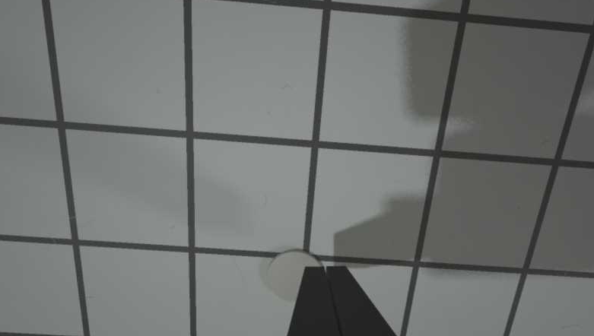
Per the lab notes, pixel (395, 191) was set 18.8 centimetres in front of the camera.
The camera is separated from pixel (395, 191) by 18.8 centimetres.
